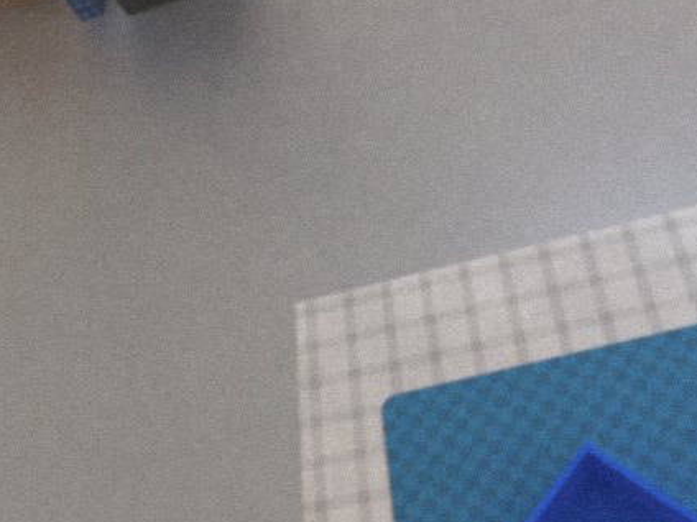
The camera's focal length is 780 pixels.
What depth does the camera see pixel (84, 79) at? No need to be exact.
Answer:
224 centimeters
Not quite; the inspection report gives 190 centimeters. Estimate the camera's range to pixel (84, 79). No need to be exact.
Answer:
190 centimeters
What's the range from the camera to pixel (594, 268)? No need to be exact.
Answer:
44 centimeters
